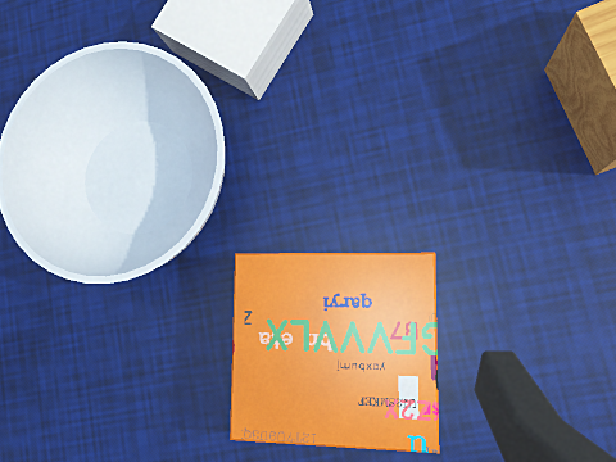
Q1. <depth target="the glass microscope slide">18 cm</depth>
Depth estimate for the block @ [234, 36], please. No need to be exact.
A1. 25 cm

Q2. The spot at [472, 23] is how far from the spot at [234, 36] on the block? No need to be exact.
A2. 10 cm

